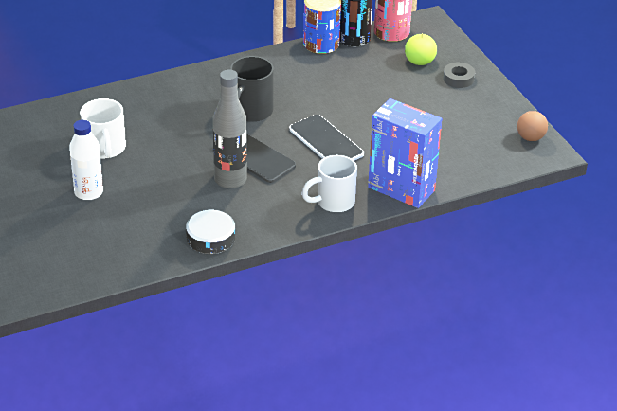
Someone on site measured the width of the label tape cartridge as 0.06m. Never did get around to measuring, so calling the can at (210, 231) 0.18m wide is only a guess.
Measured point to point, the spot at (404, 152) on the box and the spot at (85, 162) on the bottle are 0.56m apart.
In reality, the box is 0.12m wide.
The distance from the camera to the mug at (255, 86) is 2.76m.
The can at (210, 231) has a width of 0.08m.
